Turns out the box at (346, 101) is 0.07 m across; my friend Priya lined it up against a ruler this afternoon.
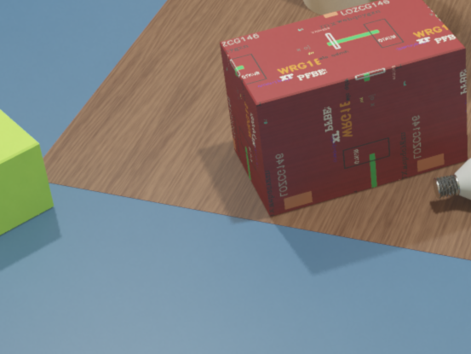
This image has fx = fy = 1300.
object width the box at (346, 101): 0.07 m
